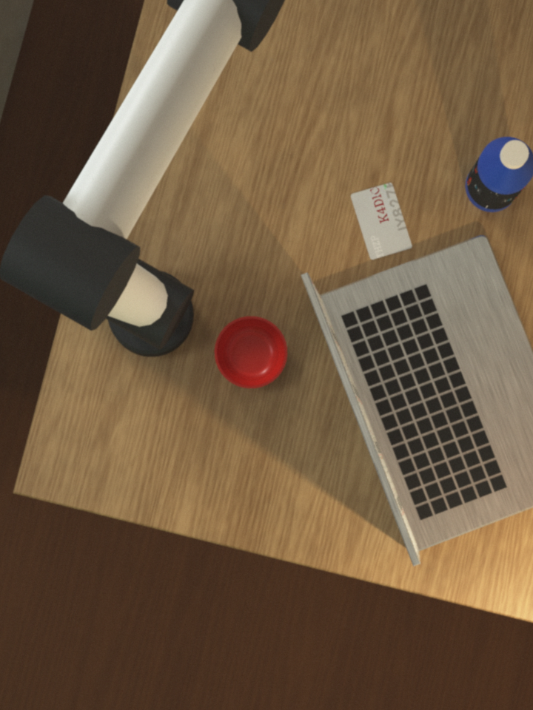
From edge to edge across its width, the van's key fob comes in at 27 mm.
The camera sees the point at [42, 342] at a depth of 2311 mm.
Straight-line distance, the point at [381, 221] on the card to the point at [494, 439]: 300 mm.
